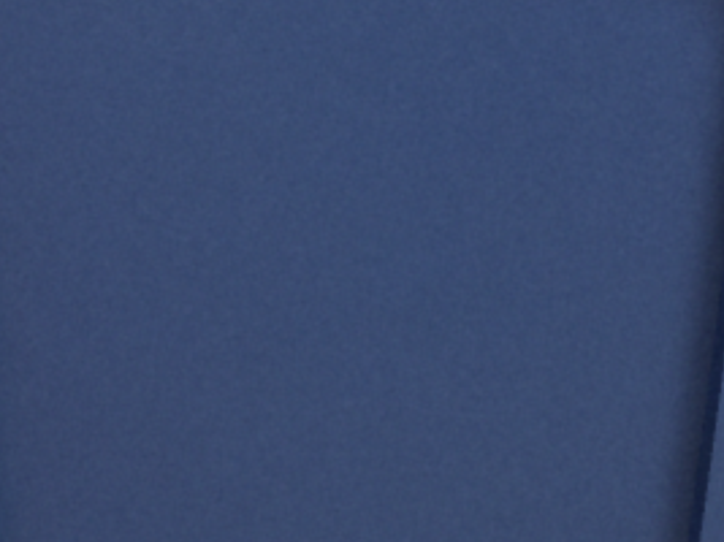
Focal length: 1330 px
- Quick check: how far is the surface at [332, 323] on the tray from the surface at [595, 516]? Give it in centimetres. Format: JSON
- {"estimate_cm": 5.5}
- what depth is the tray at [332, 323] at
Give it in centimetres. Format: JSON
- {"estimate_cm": 21.5}
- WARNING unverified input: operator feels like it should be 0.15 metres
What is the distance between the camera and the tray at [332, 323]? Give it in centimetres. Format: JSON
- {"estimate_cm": 21.5}
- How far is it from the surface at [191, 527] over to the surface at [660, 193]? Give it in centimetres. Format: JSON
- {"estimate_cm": 9.7}
